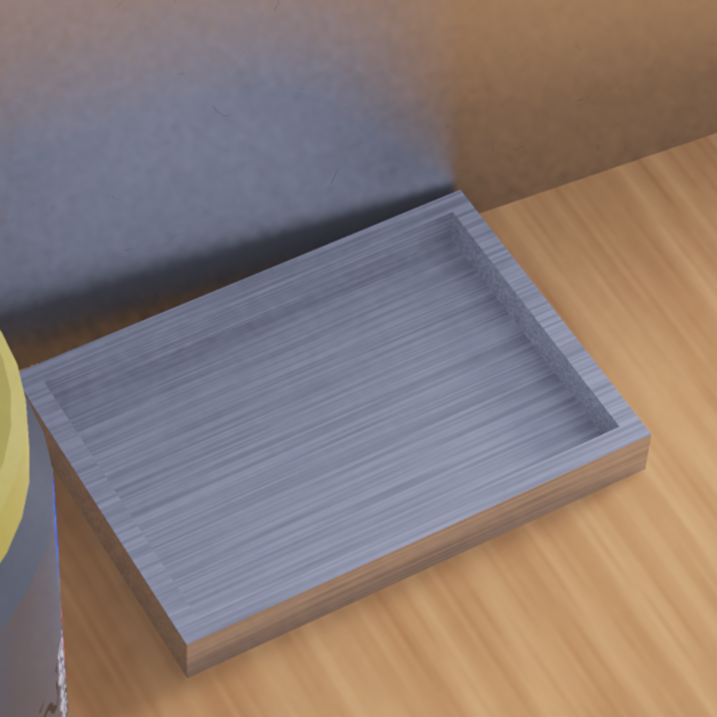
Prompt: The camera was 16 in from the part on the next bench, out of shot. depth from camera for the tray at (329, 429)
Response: About 24.7 in.

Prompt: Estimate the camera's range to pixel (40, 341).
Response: Roughly 25 in.

